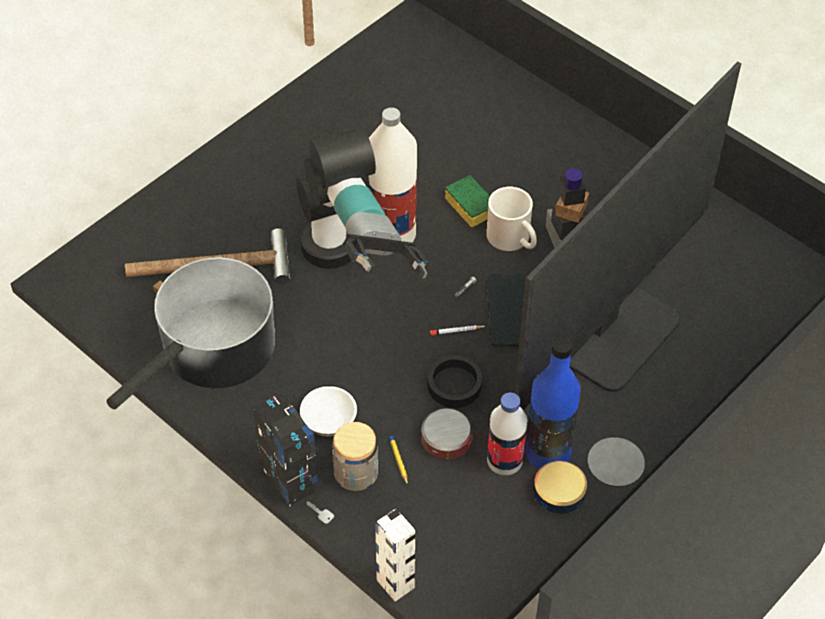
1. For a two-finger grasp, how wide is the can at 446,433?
Roughly 0.3 feet.
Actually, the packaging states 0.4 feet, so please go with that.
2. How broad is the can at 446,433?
0.4 feet.
